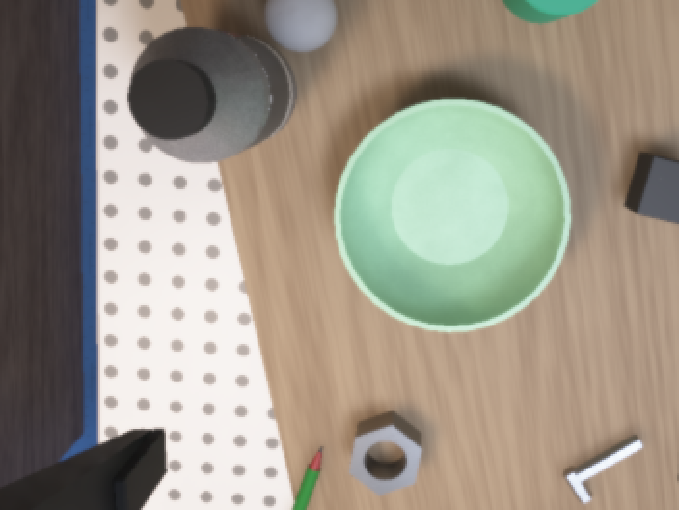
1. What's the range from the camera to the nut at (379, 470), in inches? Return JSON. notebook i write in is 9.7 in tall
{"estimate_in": 18.2}
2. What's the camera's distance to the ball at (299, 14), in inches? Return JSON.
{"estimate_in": 15}
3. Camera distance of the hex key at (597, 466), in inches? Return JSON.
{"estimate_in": 17.8}
